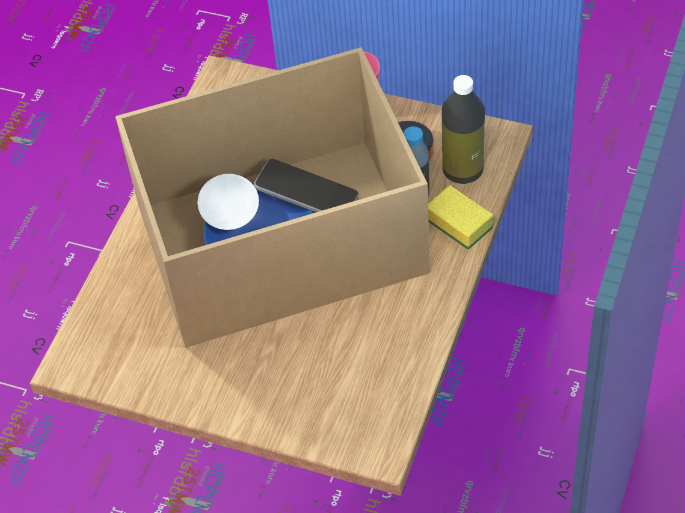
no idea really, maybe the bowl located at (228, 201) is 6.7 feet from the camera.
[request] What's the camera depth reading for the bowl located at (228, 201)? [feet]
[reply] Somewhere near 8.3 feet.
